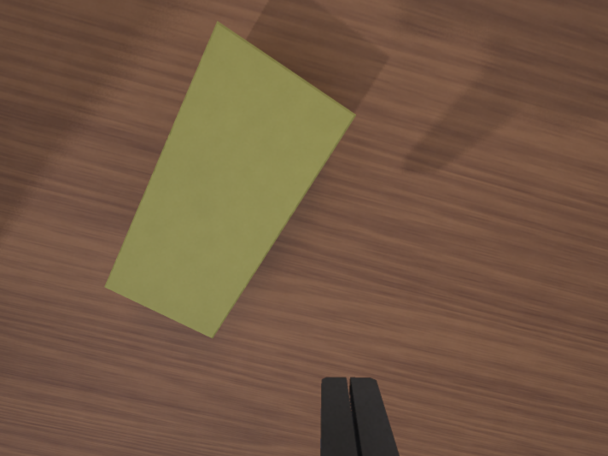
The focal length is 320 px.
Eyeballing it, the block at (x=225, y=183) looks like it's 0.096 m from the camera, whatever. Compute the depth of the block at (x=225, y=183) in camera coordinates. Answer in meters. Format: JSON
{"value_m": 0.109}
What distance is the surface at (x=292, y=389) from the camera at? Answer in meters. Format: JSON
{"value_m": 0.201}
